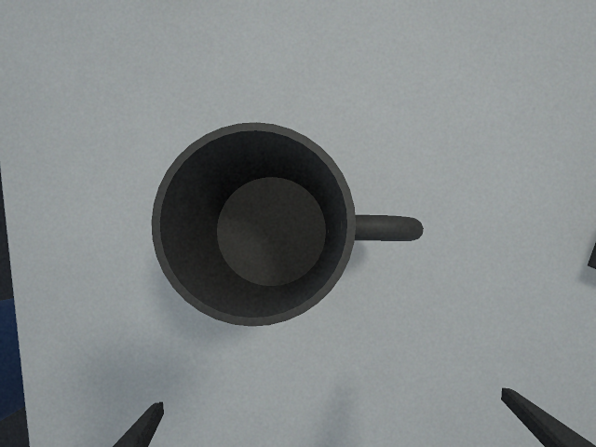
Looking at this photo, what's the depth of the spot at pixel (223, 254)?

Roughly 222 mm from the viewpoint.

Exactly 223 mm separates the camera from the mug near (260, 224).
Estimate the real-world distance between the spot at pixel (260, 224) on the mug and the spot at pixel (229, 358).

83 mm

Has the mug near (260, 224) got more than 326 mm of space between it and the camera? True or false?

false

